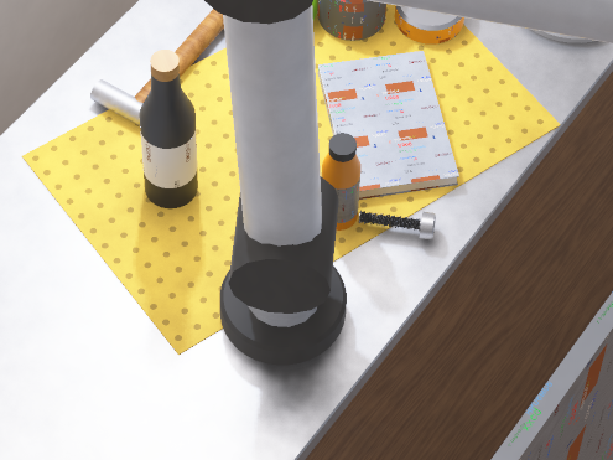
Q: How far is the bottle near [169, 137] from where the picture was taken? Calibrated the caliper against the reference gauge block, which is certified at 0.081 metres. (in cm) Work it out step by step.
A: True span ≈ 5.8 cm
Endpoints: (140, 130), (194, 127)
Span in the image = √((194 − 140)² + (130 − 127)²) = 54 px
Focal length ≈ 2090 px
Depth = focal length × true span / span in the image = 2090 × 5.8 / 54 = 224.5 cm
